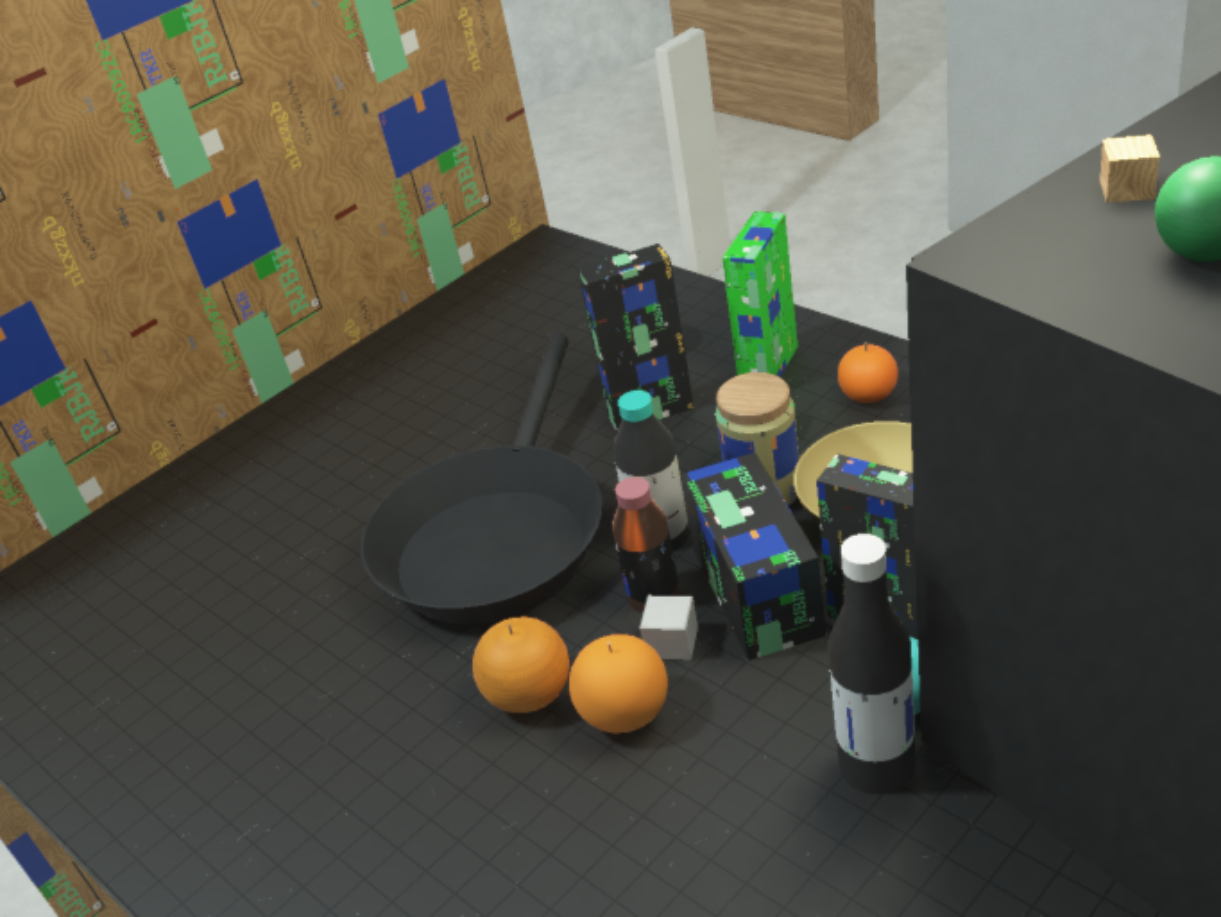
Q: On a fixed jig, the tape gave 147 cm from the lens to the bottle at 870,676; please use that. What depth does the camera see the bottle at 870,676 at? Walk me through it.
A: Distance from the camera ≈ 147.0 cm, as given
There's nothing to calculate: the depth is 147.0 cm.
